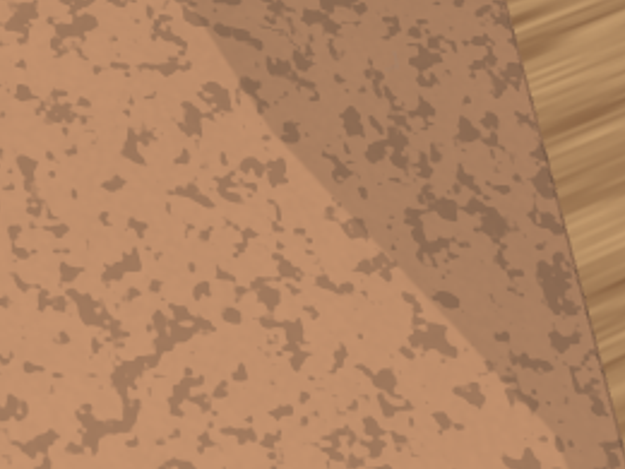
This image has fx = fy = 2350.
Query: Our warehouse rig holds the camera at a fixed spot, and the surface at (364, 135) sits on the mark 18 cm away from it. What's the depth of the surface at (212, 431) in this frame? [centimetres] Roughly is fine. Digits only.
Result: 16
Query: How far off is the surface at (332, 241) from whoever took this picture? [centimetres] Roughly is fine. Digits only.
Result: 17
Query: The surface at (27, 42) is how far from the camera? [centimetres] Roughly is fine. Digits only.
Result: 17
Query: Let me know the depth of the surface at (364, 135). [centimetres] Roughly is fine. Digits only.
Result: 18
